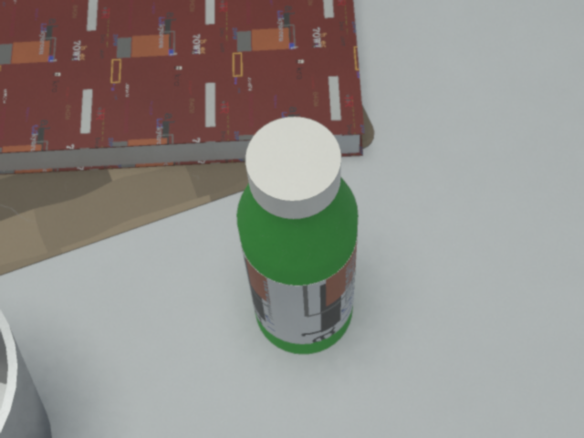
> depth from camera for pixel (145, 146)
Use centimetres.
About 44.7 centimeters
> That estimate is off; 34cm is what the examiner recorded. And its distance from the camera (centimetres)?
34 centimeters
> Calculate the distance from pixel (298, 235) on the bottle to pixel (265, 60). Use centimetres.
About 12.1 centimeters
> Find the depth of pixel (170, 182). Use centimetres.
About 34.8 centimeters
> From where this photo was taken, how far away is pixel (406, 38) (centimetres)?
About 37.2 centimeters
